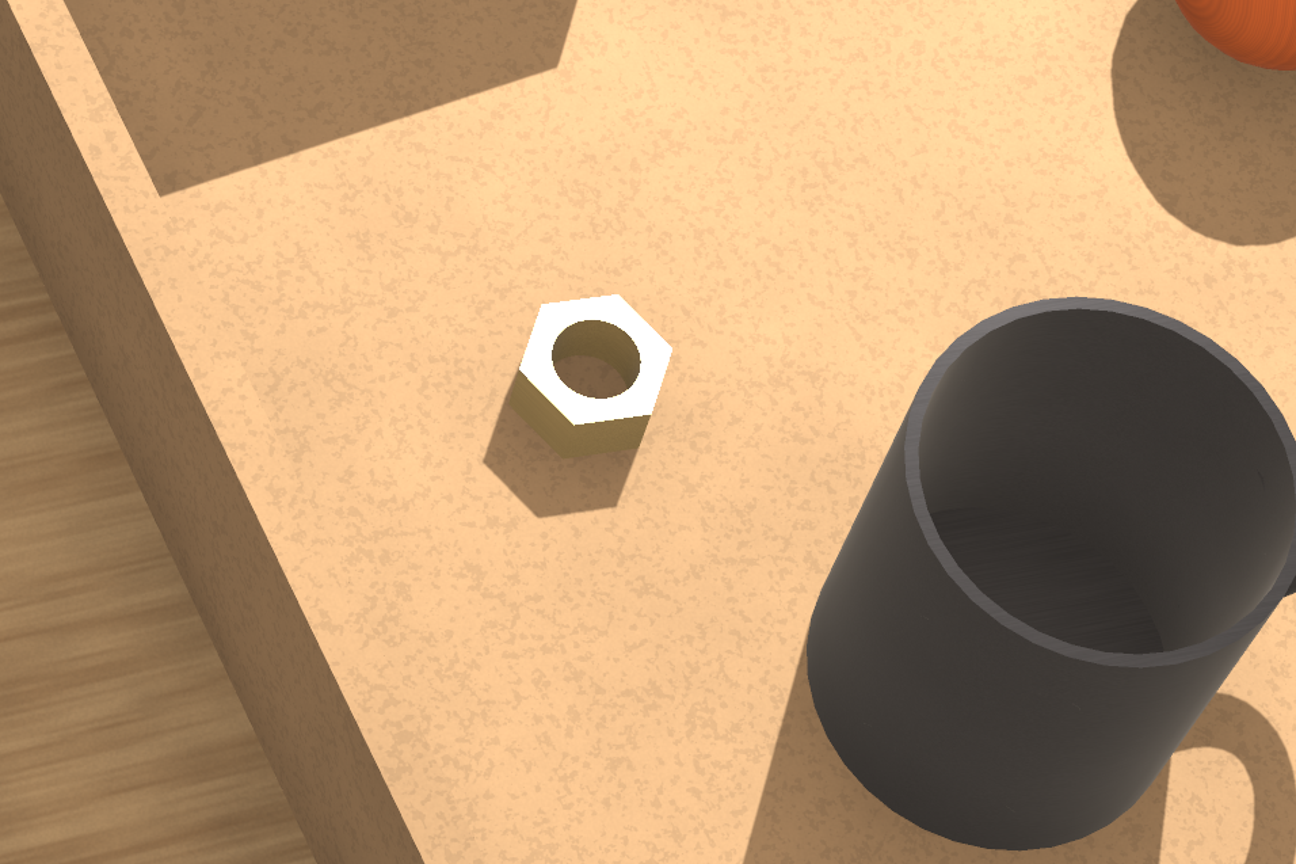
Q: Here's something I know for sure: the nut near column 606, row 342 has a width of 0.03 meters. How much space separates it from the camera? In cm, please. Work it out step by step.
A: Physical size ≈ 3.0 cm (given)
Edge pixels: (525, 355), (655, 398)
Size in the image = sqrt((655 - 525)^2 + (398 - 355)^2) = 137 px
Focal length ≈ 4120 px
Distance = focal length * physical size / size in the image = 4120 * 3.0 / 137 = 90.2 cm
